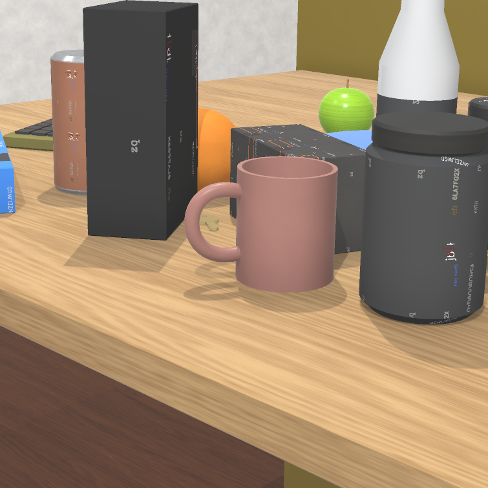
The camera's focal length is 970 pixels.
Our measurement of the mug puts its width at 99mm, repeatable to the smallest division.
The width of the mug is 99mm.
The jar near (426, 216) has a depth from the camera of 568mm.
